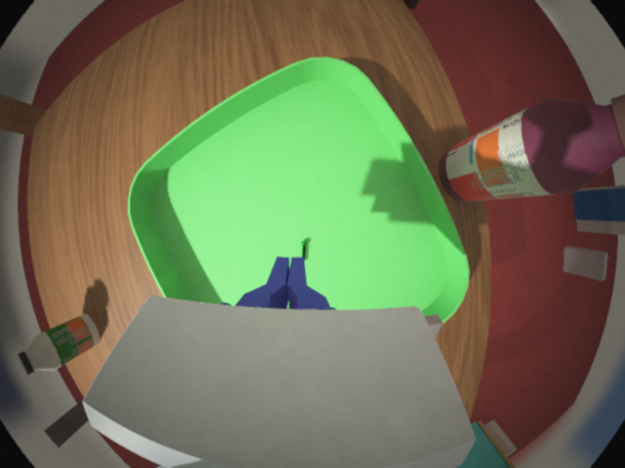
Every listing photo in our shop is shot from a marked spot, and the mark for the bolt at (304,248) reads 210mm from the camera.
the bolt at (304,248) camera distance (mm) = 210
